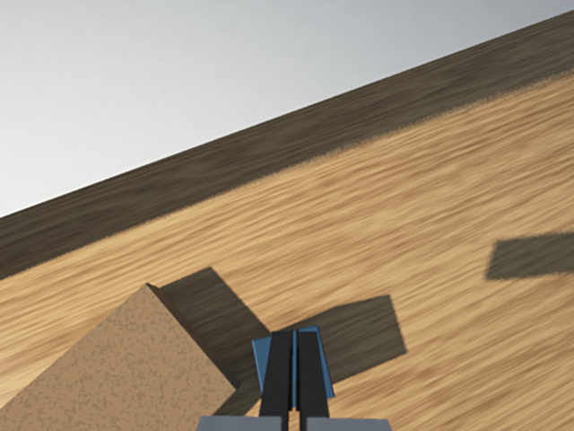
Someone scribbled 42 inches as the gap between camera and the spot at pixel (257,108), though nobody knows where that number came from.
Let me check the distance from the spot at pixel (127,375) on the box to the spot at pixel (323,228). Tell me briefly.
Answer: Straight line: 5.9 inches.
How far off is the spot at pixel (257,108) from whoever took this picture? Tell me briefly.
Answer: 53.5 inches or so.
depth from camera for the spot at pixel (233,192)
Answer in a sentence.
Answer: I'd say 10.3 inches.
